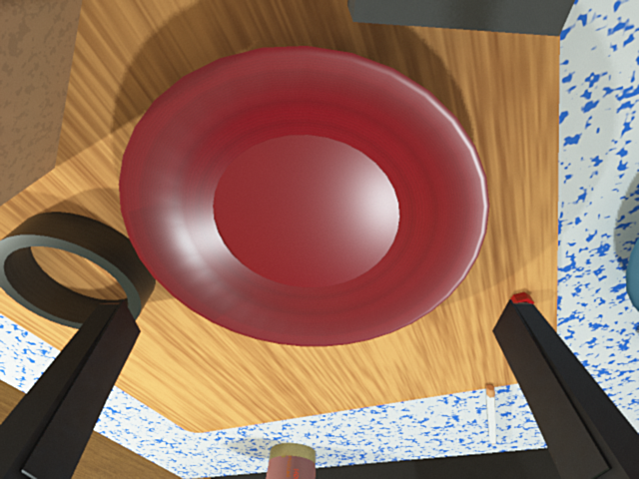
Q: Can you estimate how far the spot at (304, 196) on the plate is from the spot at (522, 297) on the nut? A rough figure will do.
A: About 17 centimetres apart.
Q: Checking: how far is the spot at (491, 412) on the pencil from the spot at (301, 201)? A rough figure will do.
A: Somewhere around 32 centimetres.
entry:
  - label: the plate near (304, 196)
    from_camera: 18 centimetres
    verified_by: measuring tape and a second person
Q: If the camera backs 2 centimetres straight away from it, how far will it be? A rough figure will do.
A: Going by the figure you gave, it's 20 centimetres.
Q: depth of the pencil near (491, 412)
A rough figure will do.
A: The camera is 32 centimetres from the pencil near (491, 412).
